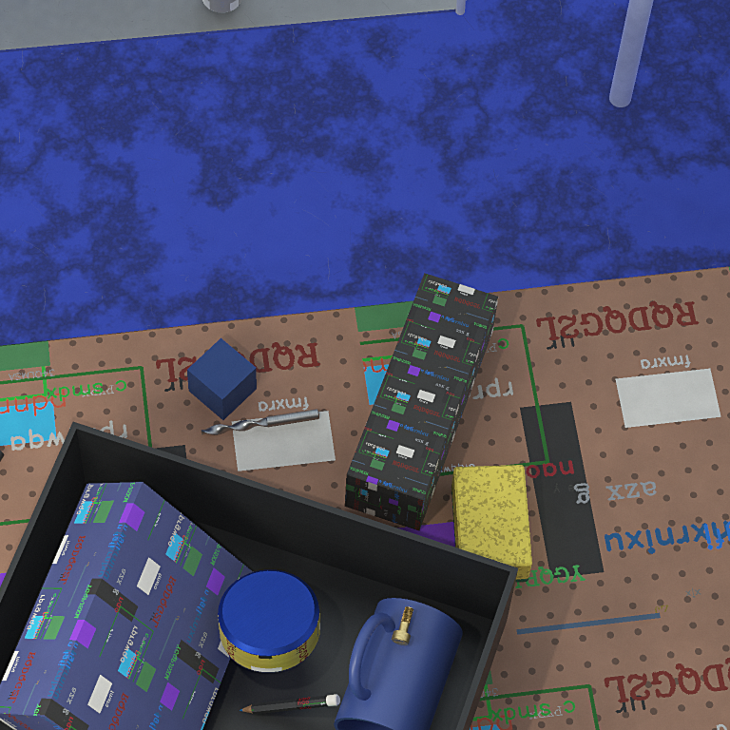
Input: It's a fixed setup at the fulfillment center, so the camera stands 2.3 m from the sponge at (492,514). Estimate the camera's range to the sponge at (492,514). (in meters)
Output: 2.3 m
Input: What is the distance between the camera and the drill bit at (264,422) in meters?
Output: 2.38 m
